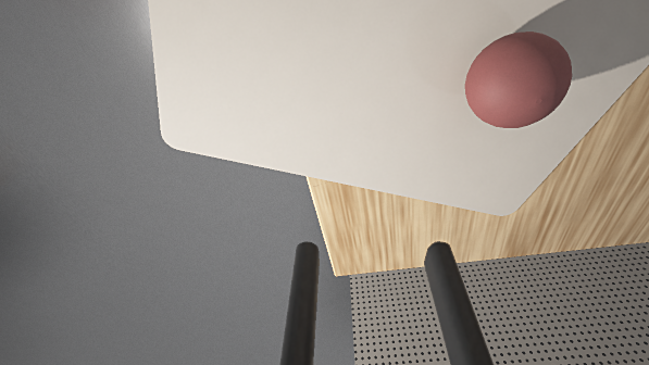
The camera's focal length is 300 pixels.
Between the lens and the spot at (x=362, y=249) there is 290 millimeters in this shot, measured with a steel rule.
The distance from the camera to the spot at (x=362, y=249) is 290 millimeters.
